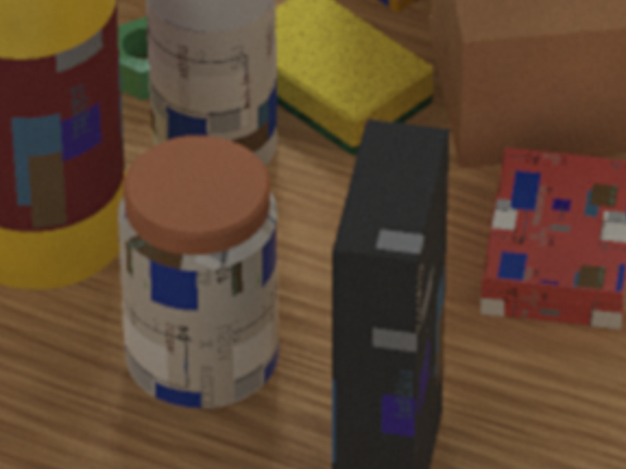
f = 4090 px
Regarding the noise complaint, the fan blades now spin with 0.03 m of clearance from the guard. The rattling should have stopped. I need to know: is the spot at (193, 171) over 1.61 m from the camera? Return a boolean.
true

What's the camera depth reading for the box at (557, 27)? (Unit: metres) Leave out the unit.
2.03

